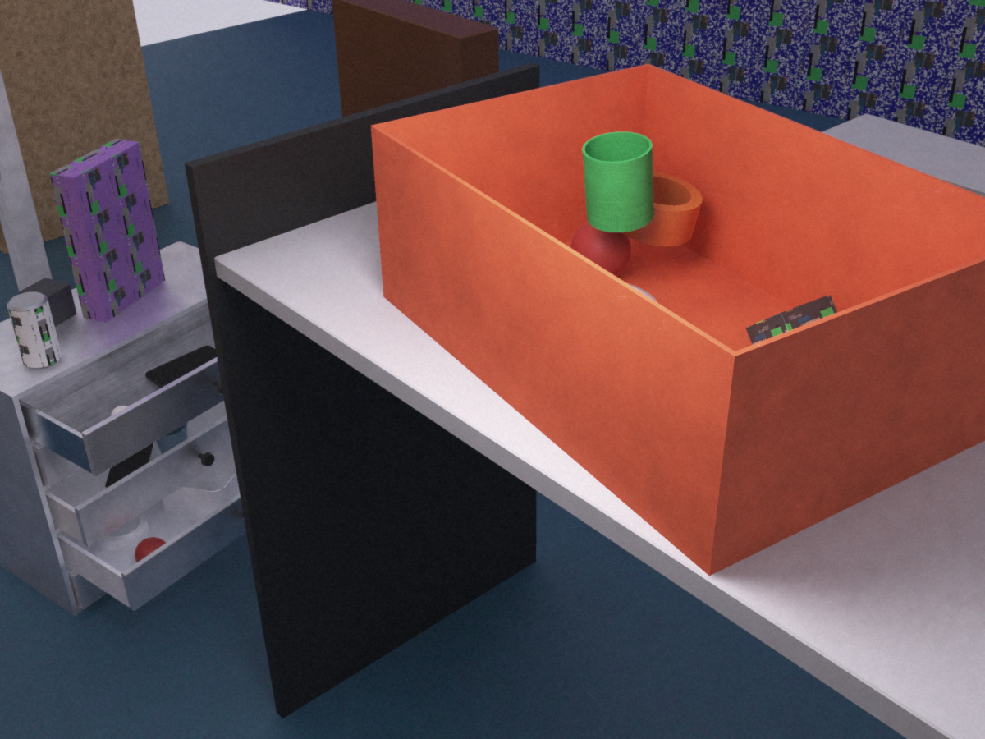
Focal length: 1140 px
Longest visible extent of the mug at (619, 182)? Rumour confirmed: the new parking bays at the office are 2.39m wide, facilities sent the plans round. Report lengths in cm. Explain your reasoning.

Depth ≈ 129.6 cm
Endpoints: (616, 132), (619, 231)
Size in pixels = √((619 − 616)² + (231 − 132)²) = 99 px
Real size = depth × size in pixels ÷ focal length = 129.6 × 99 ÷ 1140 = 11.3 cm
